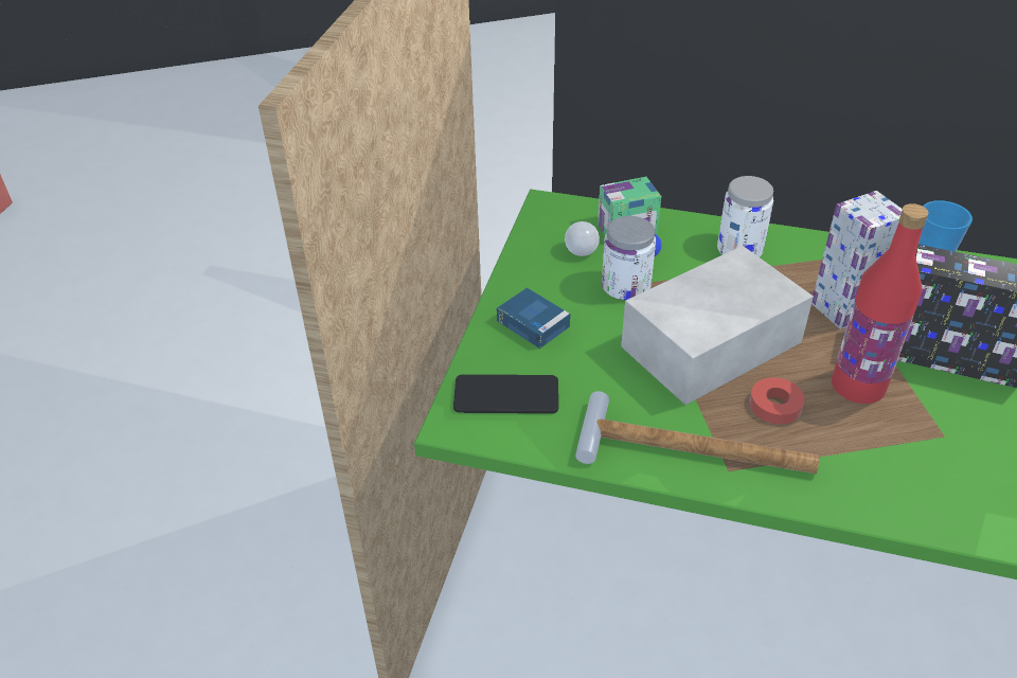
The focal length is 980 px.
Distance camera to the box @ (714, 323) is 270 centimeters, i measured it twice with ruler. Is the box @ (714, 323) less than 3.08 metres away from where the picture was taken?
yes
